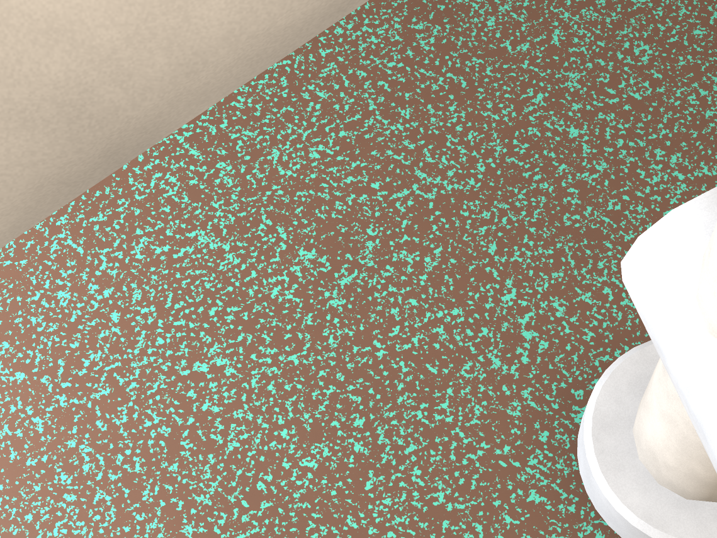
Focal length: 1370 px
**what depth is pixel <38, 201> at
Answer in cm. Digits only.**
24.9

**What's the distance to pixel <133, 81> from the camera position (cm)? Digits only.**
23.1

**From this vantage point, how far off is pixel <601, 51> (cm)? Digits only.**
94.3

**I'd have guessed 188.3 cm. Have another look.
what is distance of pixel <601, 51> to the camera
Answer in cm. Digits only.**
94.3

